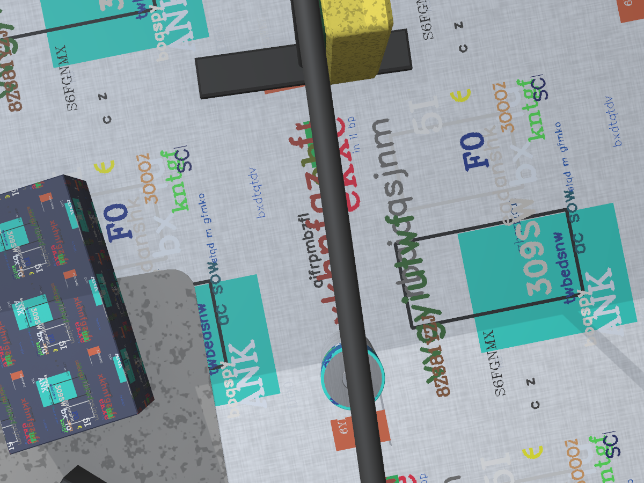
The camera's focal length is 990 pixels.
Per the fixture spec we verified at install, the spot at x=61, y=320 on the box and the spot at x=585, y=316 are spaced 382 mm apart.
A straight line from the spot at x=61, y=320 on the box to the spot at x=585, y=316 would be 382 mm long.
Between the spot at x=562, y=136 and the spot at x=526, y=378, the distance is 185 mm.
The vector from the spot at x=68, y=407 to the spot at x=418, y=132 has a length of 322 mm.
